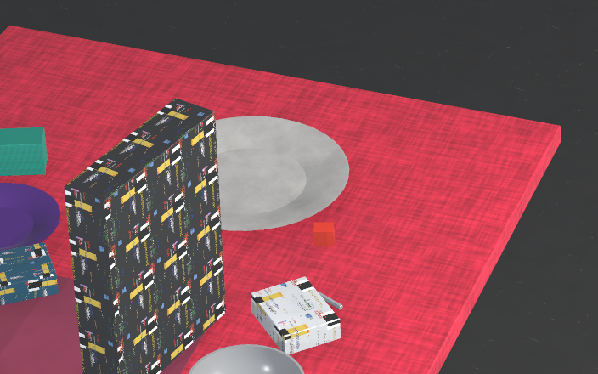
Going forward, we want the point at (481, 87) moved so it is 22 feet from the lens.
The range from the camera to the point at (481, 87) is 15 feet.
